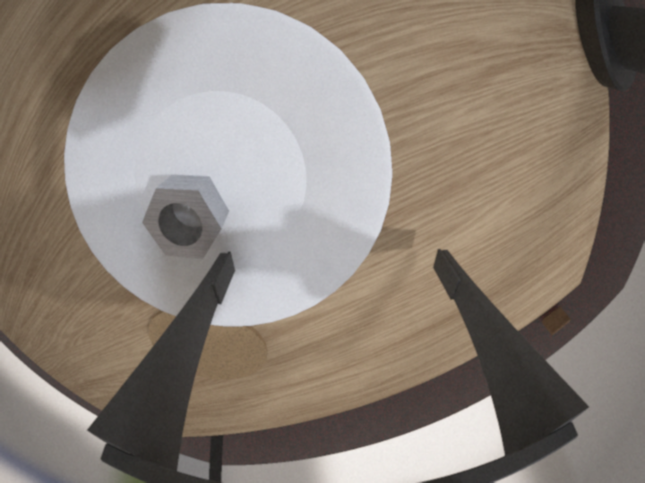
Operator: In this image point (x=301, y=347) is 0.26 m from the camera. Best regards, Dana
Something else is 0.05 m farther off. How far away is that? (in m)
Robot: 0.31 m
